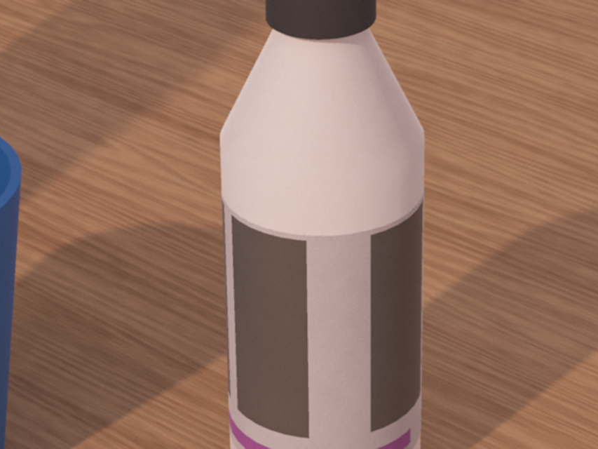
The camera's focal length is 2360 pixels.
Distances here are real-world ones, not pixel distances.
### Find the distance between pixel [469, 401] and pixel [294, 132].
14.6cm

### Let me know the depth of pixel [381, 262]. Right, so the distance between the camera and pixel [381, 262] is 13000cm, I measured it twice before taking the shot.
I think there's been a mix-up: it looks like 64.9cm, not 13000cm.

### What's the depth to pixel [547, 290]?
79.9cm

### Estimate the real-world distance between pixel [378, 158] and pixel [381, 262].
3.1cm

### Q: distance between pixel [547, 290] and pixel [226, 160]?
18.8cm

